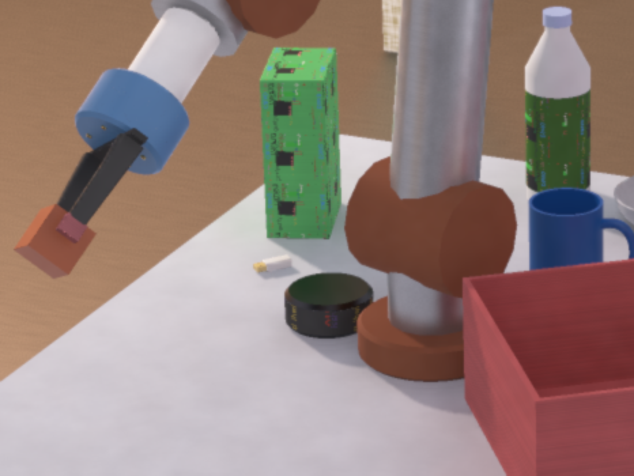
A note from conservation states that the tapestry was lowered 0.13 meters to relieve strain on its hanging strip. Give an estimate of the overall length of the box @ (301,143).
about 0.19 meters
